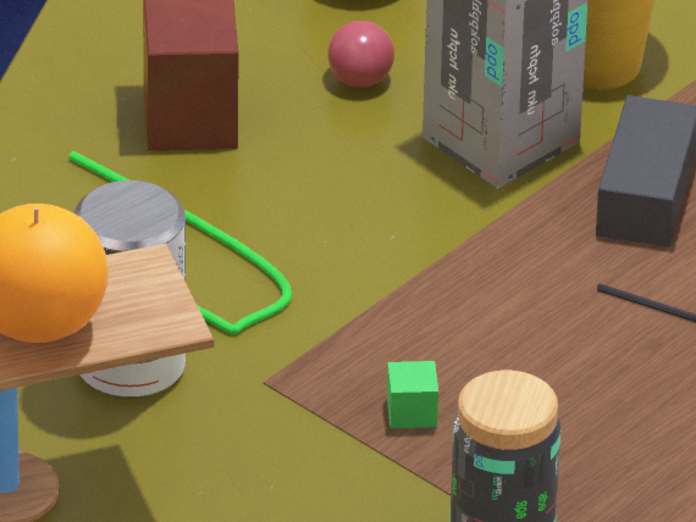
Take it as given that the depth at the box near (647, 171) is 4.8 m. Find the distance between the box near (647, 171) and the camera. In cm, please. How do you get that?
Depth = 480.0 cm (from the question)
So the depth is 480.0 cm.
